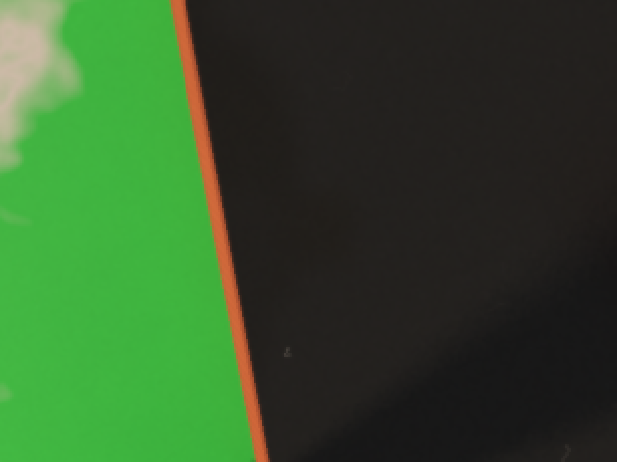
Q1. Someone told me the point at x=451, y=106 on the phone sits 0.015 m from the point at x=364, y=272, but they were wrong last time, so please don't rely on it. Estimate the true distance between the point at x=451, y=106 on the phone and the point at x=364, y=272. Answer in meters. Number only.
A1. 0.026

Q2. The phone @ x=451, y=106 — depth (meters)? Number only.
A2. 0.125

